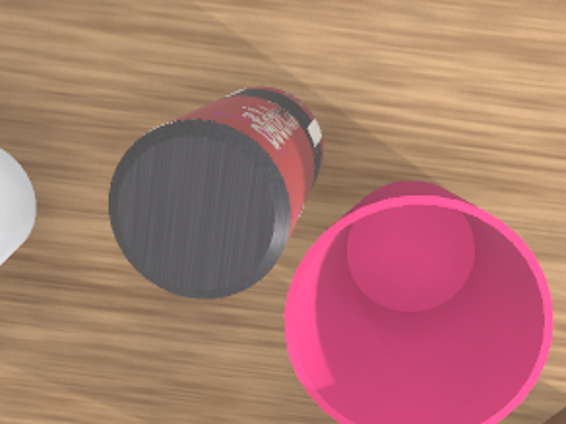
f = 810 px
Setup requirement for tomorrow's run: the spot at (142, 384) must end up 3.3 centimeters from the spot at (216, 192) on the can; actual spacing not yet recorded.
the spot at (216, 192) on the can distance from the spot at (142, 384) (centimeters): 19.4
